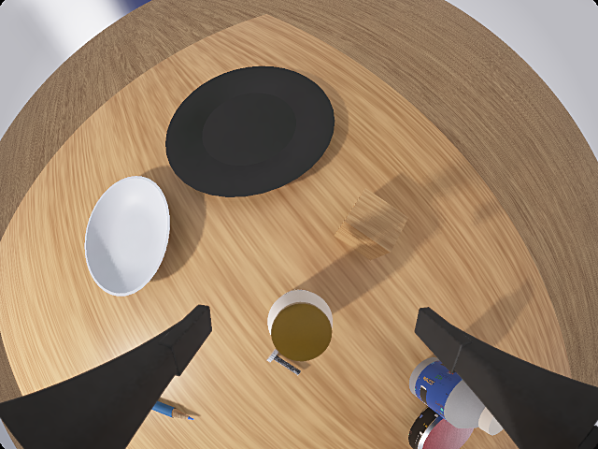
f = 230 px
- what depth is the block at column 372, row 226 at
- The camera is separated from the block at column 372, row 226 by 184mm.
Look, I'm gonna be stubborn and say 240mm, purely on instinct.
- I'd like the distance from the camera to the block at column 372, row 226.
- The z-distance from the camera to the block at column 372, row 226 is 184mm.
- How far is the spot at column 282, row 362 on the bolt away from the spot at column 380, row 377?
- Straight-line distance, the spot at column 282, row 362 on the bolt to the spot at column 380, row 377: 107mm.
